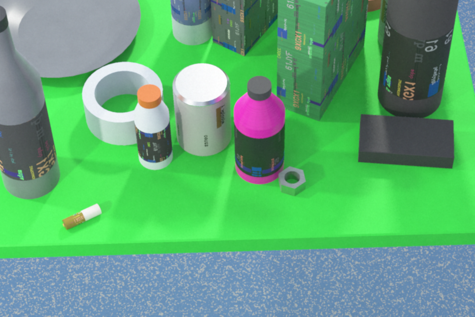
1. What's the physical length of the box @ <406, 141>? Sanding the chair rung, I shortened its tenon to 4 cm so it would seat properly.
Approximately 12 cm
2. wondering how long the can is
Approximately 13 cm
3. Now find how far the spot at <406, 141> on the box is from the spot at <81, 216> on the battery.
Approximately 44 cm
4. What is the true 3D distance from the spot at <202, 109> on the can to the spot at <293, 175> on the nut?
Approximately 15 cm
